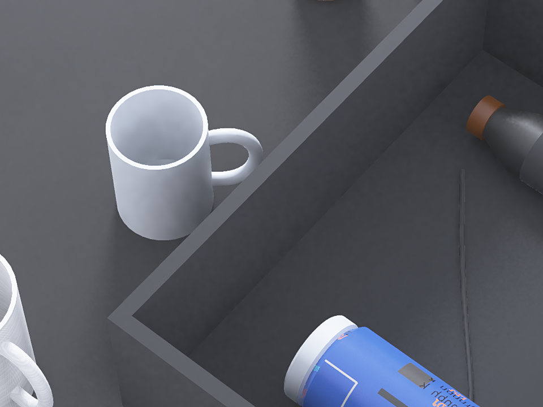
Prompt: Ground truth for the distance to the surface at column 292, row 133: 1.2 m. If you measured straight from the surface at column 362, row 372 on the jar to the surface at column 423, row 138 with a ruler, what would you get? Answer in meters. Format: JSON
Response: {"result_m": 0.21}

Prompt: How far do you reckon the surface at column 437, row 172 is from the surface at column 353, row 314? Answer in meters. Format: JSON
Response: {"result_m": 0.11}

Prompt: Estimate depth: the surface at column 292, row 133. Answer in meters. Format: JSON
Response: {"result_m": 1.2}

